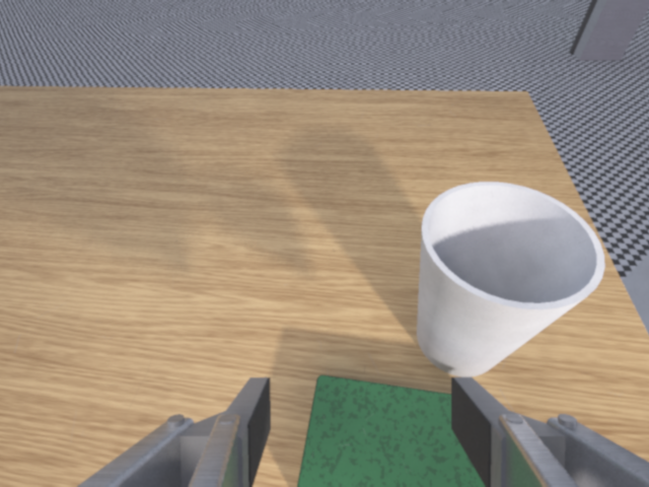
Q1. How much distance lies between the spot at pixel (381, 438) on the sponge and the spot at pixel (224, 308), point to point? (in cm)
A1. 15 centimetres

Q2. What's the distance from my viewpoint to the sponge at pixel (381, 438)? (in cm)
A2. 17.9 centimetres

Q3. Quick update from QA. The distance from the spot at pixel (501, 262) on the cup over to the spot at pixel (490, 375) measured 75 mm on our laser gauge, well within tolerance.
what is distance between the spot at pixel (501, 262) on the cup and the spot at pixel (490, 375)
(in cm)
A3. 7.5 centimetres

